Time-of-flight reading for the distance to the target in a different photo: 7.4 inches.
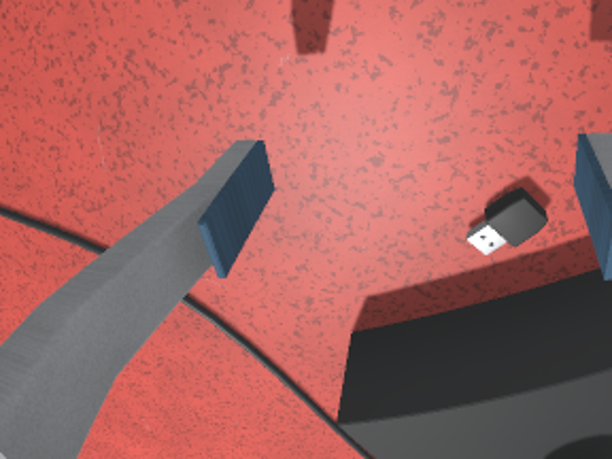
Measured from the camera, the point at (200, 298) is 10.4 inches away.
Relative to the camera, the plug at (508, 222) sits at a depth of 7 inches.
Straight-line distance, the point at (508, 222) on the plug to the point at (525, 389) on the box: 2.6 inches.
